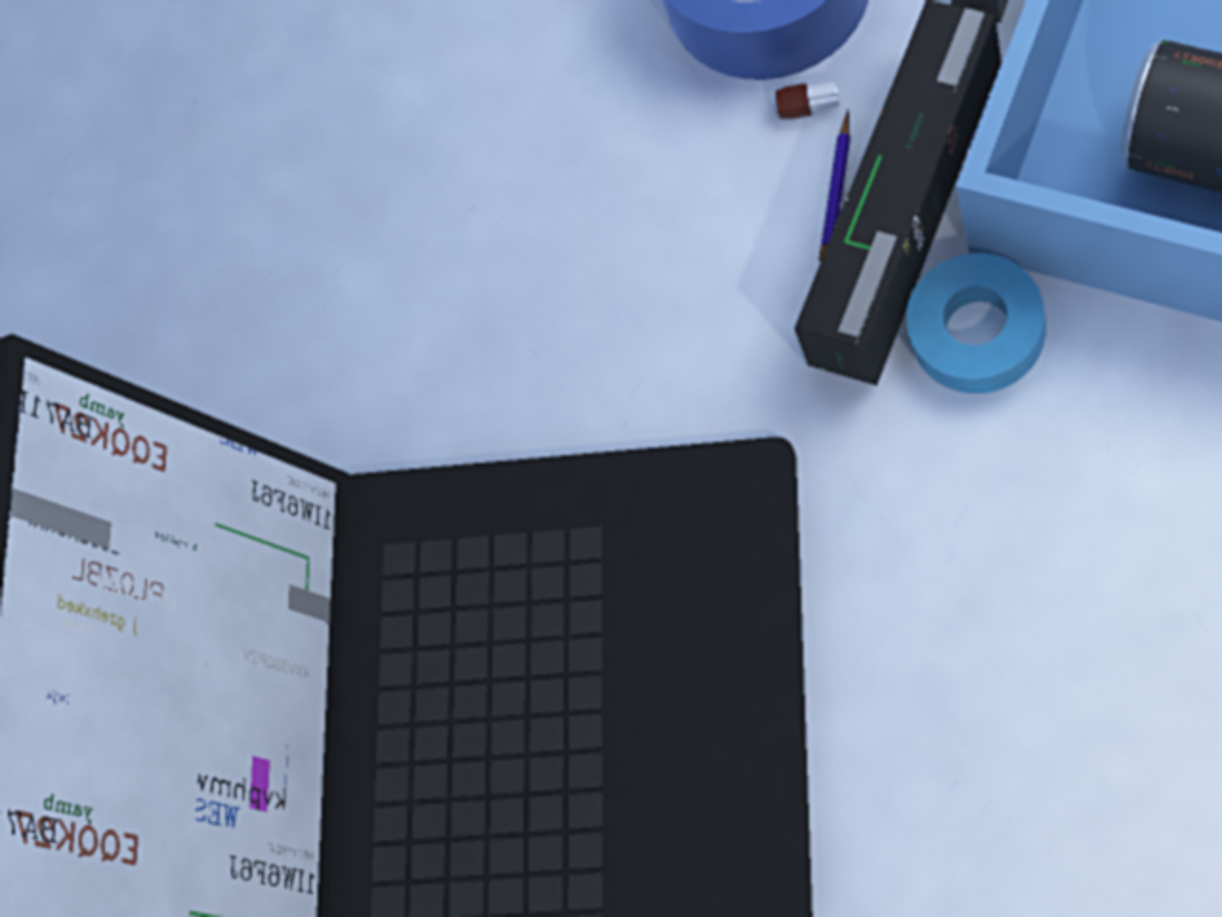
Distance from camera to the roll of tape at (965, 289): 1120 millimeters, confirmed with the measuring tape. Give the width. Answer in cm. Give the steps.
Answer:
Distance from the camera = 112.0 cm (given)
Opposite edges: (907, 322), (1045, 322)
Size in the image = 1045 - 907 = 138 px
Focal length ≈ 2270 px
Actual size = distance from the camera * size in the image / focal length = 112.0 * 138 / 2270 = 6.8 cm
